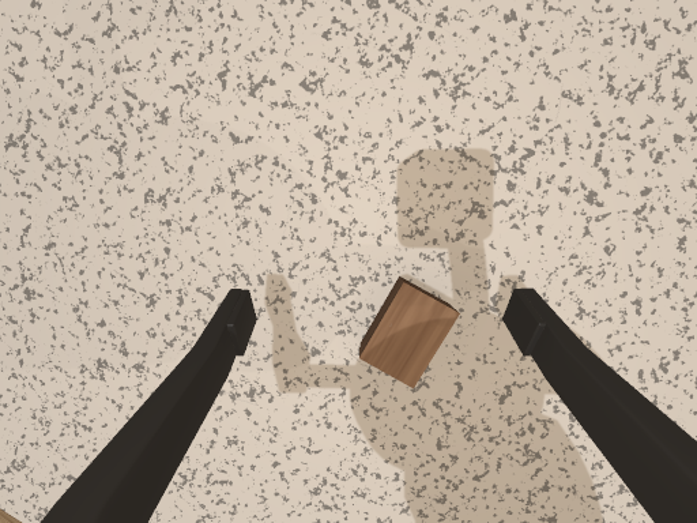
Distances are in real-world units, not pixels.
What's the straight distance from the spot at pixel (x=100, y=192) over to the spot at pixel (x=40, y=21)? 0.078 meters.
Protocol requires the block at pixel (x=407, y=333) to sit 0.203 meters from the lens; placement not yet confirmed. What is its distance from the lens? 0.118 meters.
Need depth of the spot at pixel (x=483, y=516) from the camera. 0.142 meters.
